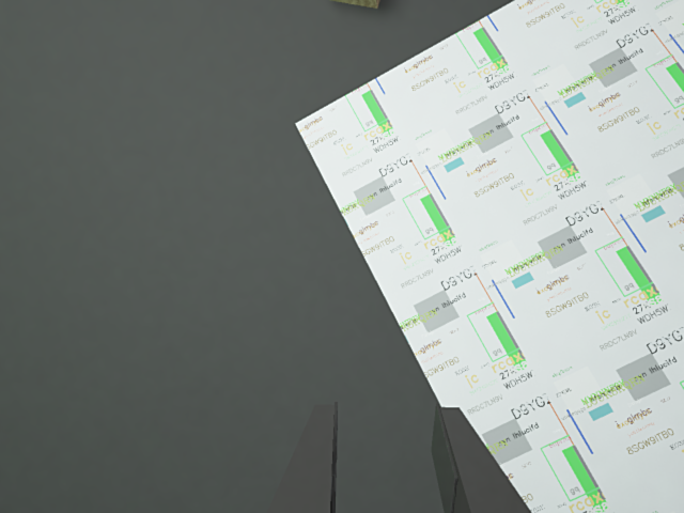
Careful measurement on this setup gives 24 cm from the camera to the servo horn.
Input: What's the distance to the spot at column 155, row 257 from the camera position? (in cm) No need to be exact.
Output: 26 cm
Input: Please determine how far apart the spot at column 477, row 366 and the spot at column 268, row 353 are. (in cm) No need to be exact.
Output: 10 cm
